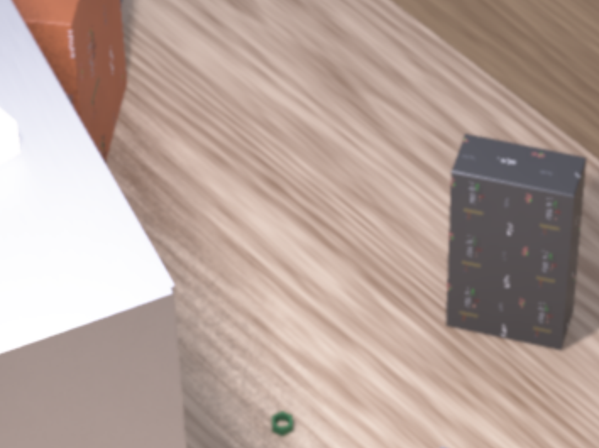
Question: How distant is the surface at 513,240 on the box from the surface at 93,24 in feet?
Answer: 1.2 feet

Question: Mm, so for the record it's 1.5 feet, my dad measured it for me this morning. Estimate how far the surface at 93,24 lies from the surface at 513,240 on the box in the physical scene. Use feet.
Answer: 1.5 feet

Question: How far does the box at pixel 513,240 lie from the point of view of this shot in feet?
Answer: 8.2 feet

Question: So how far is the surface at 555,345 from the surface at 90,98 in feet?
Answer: 1.6 feet

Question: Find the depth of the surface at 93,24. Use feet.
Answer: 8.7 feet

